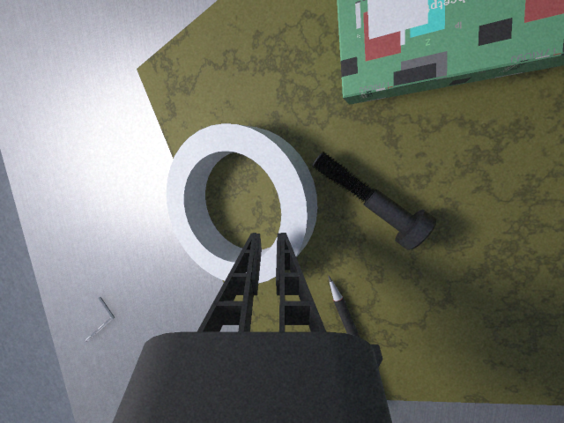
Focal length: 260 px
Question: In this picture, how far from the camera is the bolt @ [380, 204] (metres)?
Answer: 0.142

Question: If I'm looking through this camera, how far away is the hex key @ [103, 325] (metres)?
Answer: 0.303

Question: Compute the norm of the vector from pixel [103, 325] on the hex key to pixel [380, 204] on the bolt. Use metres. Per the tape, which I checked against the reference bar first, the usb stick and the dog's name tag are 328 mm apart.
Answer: 0.338

